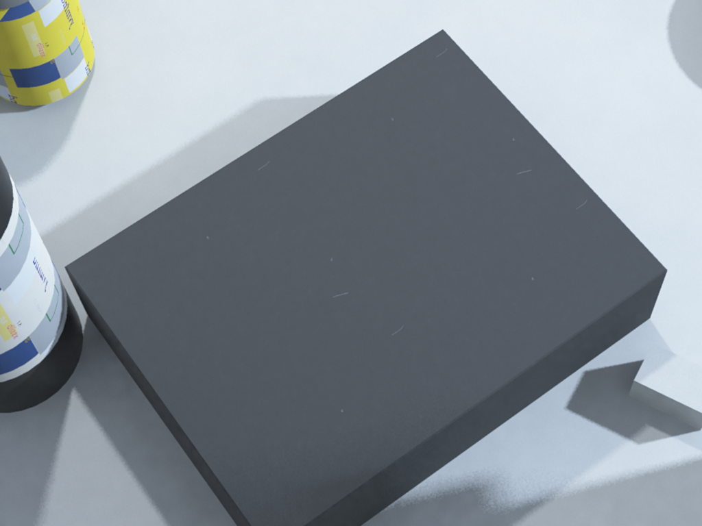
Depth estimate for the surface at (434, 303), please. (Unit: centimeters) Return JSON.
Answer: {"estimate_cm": 69.8}
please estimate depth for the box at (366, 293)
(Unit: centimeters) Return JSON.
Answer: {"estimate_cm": 70.2}
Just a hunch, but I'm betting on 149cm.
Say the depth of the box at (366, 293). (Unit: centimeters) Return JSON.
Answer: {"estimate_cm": 70.2}
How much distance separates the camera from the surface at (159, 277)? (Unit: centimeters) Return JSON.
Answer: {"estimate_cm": 70.9}
